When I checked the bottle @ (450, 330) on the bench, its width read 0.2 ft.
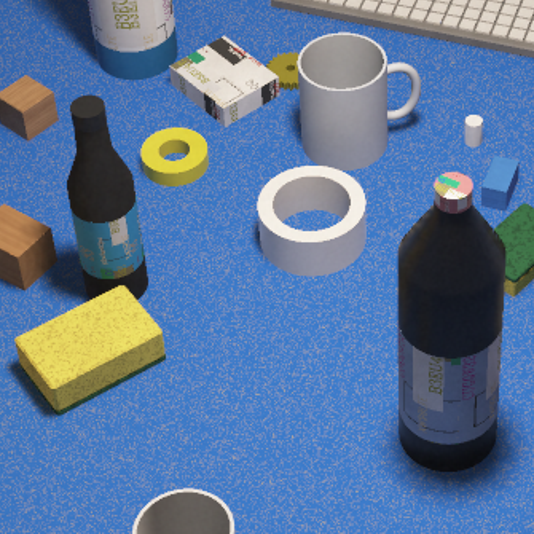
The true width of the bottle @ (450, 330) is 0.2 ft.
